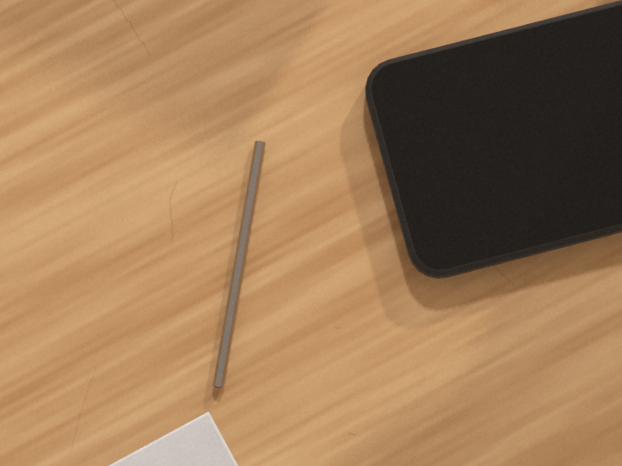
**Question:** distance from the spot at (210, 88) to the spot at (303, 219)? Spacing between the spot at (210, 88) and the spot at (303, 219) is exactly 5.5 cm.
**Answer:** I get 5.5 cm.

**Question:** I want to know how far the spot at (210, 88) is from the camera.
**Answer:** The camera is 99.8 cm from the spot at (210, 88).

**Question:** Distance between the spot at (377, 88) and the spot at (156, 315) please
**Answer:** I get 10.6 cm.

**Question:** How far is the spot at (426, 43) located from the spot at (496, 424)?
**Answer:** I get 13.2 cm.

